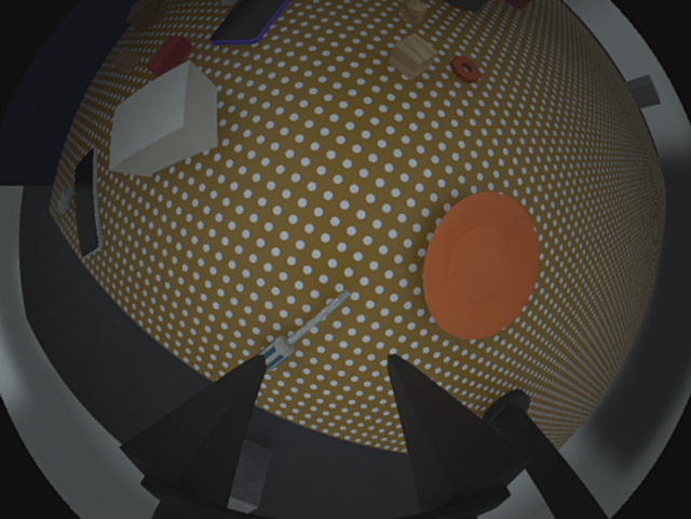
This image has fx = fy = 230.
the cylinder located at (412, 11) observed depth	137 mm
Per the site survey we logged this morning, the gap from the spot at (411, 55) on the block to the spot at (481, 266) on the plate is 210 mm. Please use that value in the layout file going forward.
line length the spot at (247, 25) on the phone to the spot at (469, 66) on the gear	250 mm
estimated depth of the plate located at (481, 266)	202 mm
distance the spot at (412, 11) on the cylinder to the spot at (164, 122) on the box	267 mm
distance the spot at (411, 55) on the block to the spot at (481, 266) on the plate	210 mm
